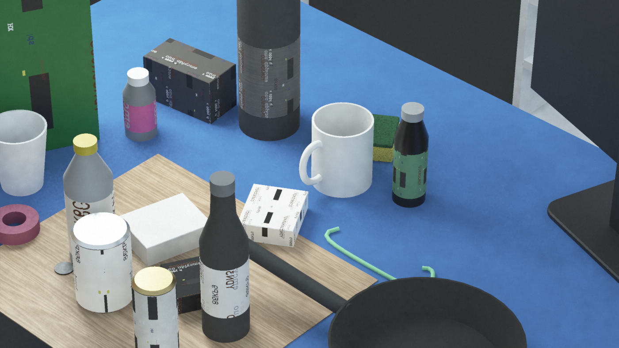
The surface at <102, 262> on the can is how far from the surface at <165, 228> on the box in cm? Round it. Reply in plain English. Roughly 16cm.
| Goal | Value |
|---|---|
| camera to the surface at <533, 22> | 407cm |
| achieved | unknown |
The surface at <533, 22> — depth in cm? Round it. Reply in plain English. Maybe 372cm.
